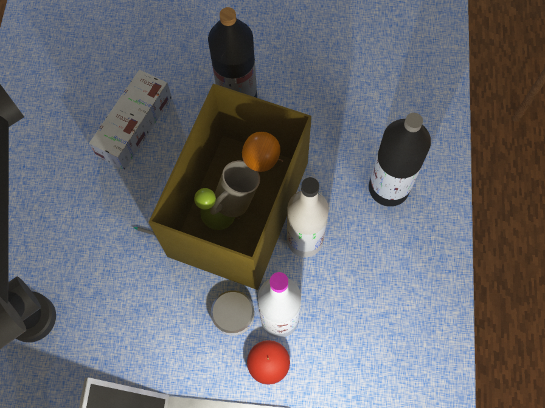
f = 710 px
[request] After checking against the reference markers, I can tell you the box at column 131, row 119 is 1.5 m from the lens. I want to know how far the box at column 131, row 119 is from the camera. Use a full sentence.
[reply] Measured from the camera, the box at column 131, row 119 is 1.5 m away.
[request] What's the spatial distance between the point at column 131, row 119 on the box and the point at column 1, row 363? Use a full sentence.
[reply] The distance from the point at column 131, row 119 on the box to the point at column 1, row 363 is 0.55 m.
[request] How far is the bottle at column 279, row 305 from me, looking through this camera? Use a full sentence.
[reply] The bottle at column 279, row 305 has a depth from the camera of 1.2 m.
